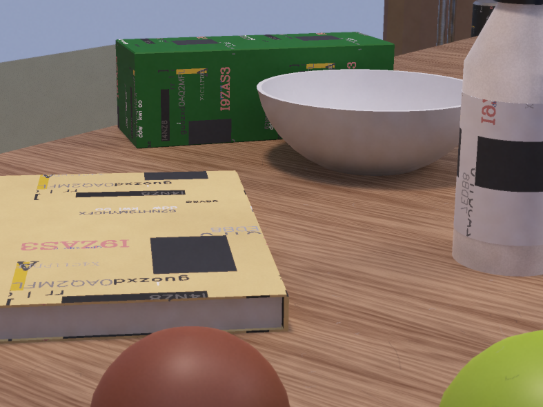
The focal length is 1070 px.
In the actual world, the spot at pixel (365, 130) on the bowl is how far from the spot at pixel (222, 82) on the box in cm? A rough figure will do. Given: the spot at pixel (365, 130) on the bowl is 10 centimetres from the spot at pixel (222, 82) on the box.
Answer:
Straight line: 10 centimetres.
